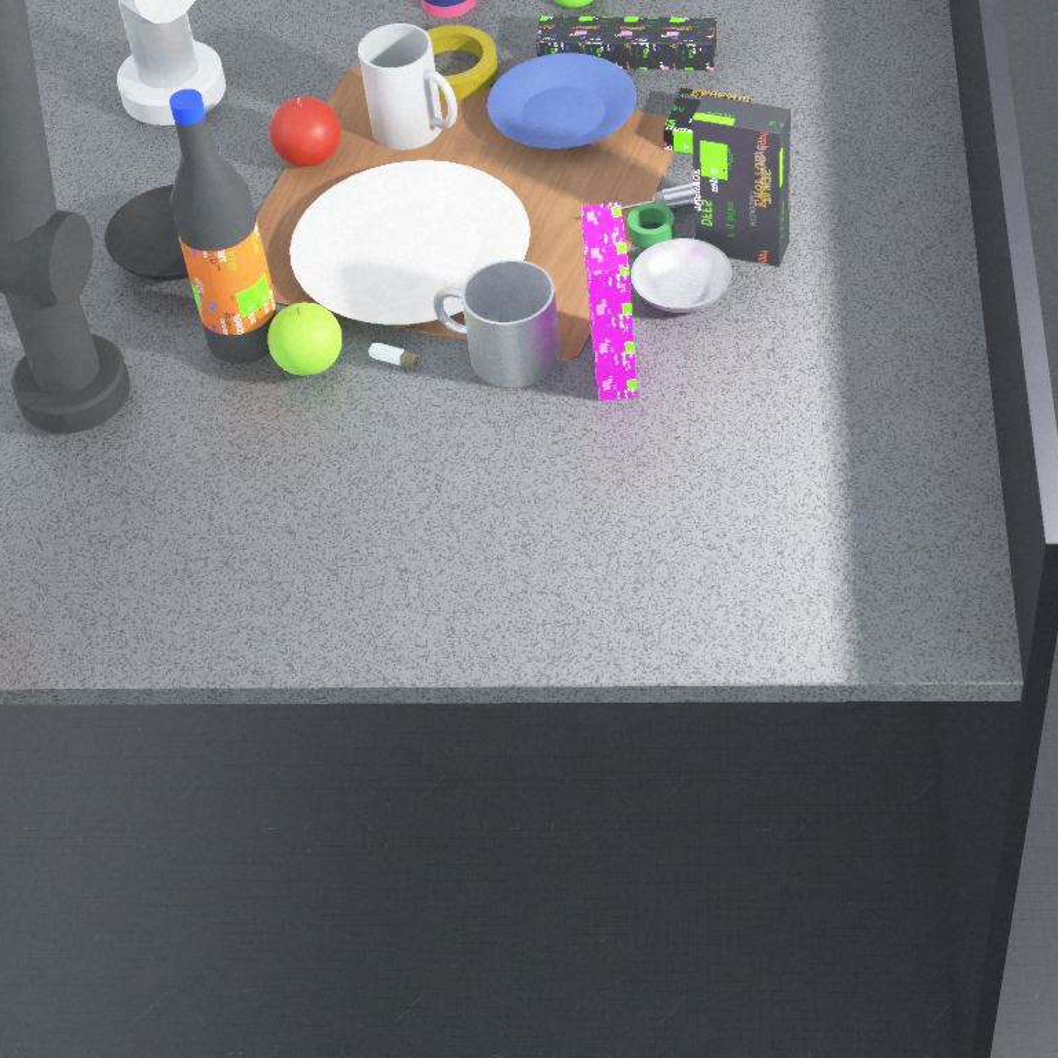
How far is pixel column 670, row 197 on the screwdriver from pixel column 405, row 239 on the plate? ~0.9 ft
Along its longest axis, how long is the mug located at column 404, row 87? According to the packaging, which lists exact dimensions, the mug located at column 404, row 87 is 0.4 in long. I think there's been a mix-up: it looks like 0.4 ft, not 0.4 in.
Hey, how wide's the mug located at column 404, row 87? ~0.3 ft
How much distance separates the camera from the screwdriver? ~7.6 ft
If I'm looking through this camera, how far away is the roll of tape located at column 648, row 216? ~7.6 ft
